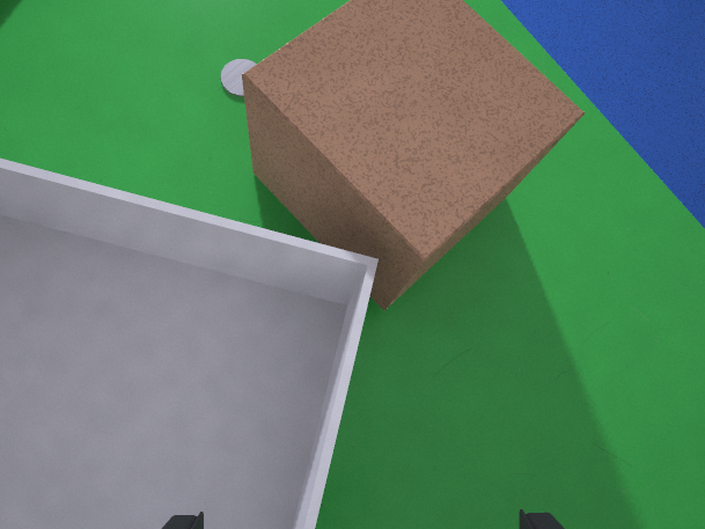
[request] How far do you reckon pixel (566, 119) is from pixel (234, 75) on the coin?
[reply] Around 0.176m
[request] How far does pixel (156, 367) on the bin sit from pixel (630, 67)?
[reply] Around 1.366m
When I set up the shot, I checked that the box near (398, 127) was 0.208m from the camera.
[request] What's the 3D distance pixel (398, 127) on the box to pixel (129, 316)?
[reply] Around 0.15m
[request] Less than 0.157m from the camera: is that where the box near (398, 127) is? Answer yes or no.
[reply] No
